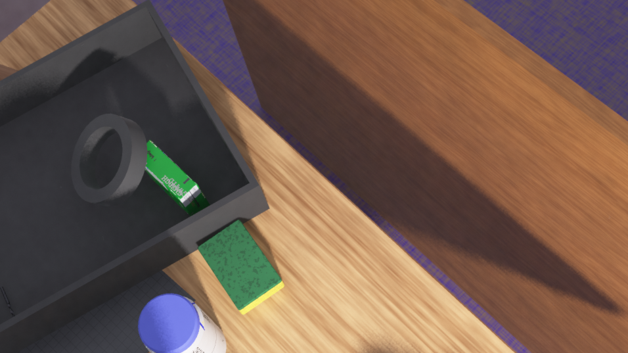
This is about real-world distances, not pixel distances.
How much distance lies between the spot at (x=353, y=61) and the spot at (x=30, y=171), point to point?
47.1 cm

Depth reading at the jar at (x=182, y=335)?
80.8 cm

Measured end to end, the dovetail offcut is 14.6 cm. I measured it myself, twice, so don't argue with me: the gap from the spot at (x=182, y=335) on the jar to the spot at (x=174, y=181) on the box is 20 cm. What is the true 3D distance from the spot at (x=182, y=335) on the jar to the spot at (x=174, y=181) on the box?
20 cm

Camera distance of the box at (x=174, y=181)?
92.3 cm

